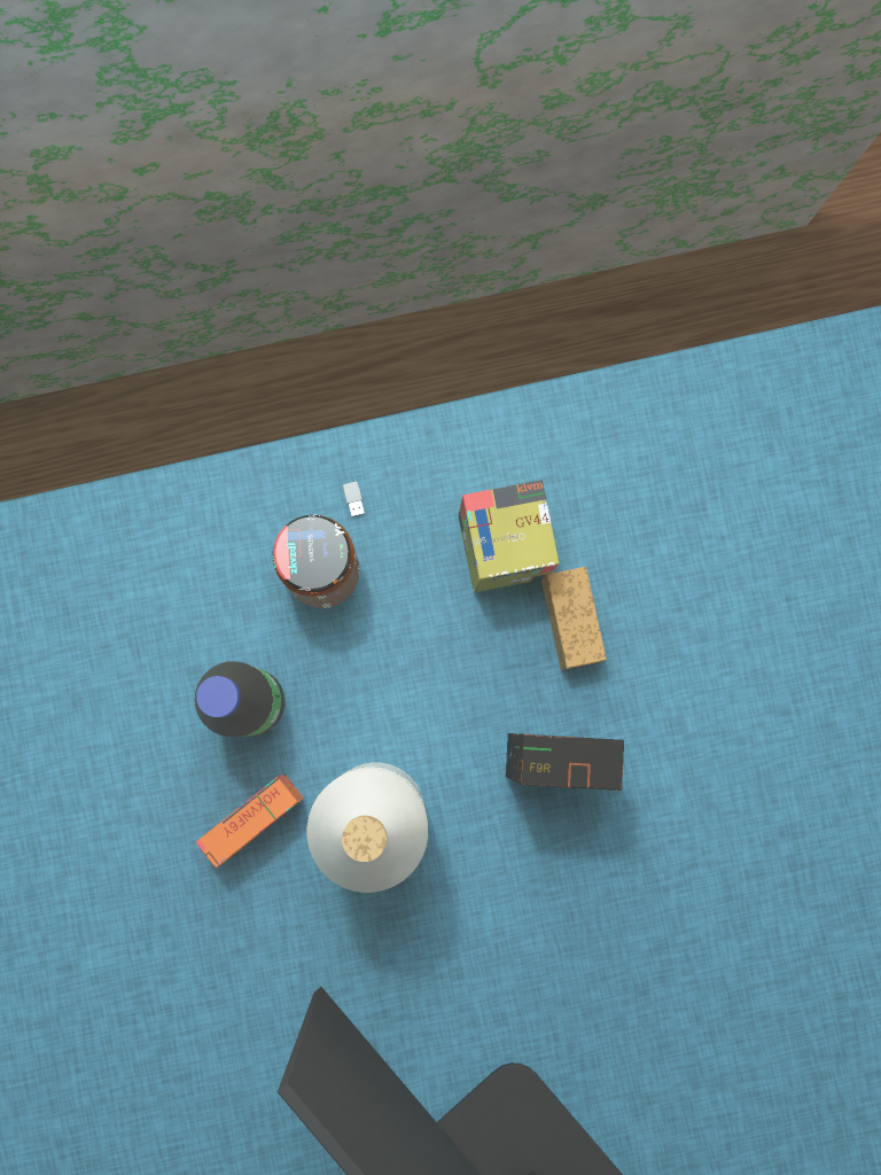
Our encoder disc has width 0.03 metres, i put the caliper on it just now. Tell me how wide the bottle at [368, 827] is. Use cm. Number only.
8.6
